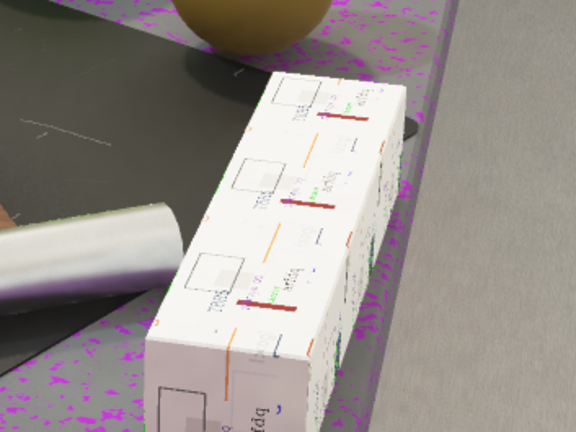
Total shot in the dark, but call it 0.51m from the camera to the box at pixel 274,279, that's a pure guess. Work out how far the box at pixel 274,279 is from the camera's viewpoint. 0.718m
